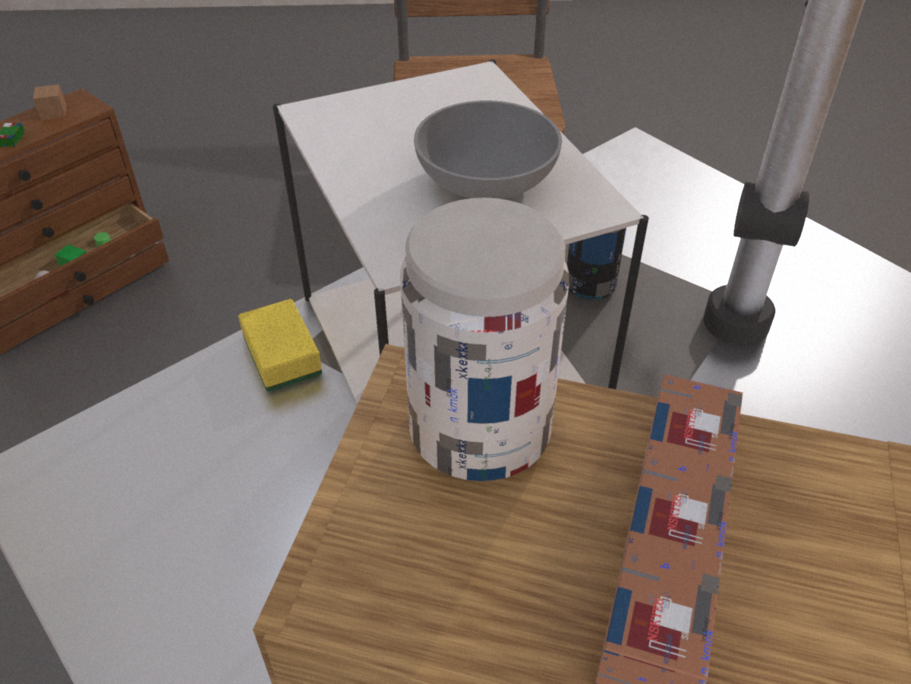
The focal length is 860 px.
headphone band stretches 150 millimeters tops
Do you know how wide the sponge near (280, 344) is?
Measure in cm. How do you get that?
Distance ≈ 93.6 cm
Edge pixels: (250, 354), (309, 334)
Span in pixels = √((309 - 250)² + (354 - 334)²) = 62 px
Actual span = distance · span in pixels / focal length = 93.6 · 62 / 860 = 6.7 cm
